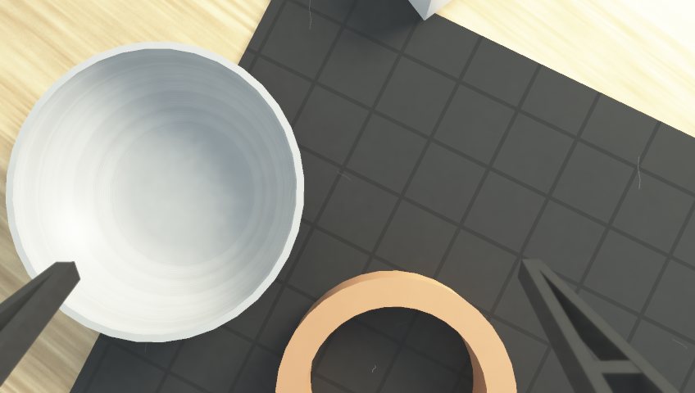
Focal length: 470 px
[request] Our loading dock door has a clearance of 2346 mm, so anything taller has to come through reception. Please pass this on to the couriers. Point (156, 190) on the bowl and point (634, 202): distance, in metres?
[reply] About 0.224 metres, straight-line.
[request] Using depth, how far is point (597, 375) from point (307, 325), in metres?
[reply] 0.141 metres
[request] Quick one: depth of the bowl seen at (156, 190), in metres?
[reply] It's roughly 0.223 metres from the lens.
